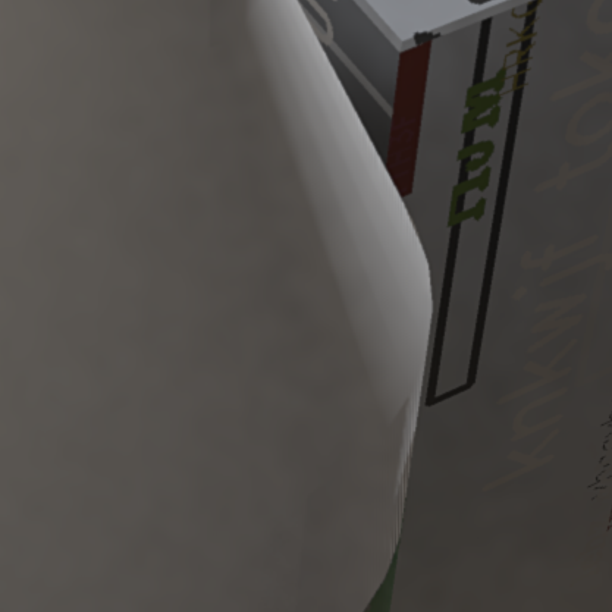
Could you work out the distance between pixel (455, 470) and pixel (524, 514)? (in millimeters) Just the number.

25

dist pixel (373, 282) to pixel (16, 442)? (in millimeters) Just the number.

44

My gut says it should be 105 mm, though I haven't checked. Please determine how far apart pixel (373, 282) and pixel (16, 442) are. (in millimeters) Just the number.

44

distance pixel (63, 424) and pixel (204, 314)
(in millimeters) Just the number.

19

